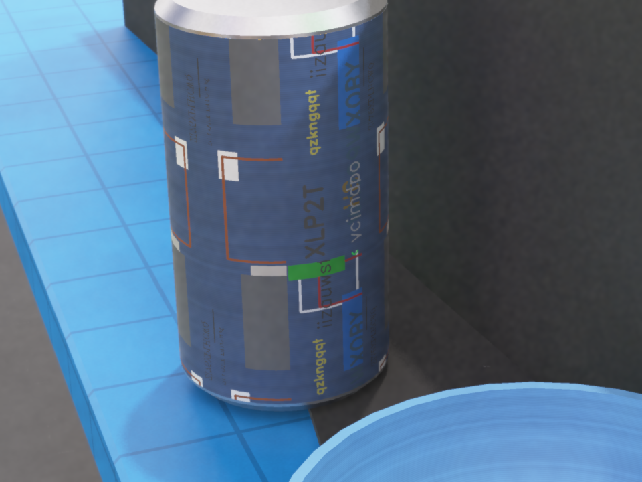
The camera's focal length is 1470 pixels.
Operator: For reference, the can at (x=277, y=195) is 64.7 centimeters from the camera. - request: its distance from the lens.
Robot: 64.7 centimeters
